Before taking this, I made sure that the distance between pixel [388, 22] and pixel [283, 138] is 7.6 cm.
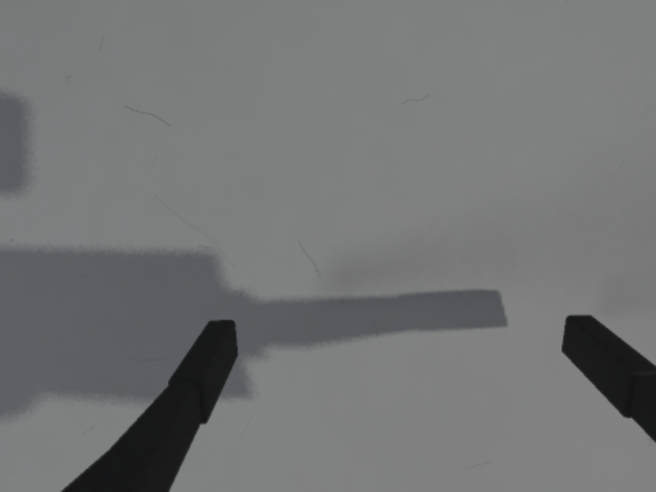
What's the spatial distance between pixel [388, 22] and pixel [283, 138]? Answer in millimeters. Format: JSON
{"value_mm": 76}
